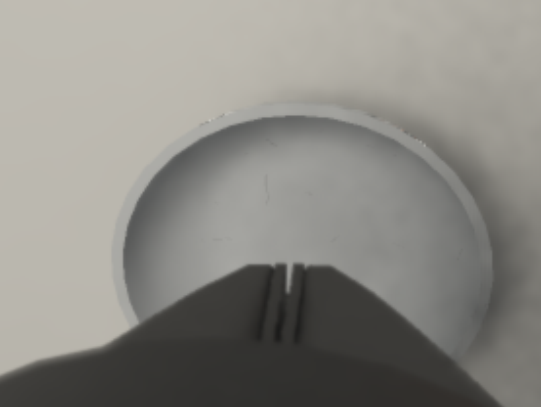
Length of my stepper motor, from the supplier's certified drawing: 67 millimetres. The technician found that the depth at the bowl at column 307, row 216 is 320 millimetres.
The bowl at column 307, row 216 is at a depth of 320 millimetres.
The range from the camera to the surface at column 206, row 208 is 320 millimetres.
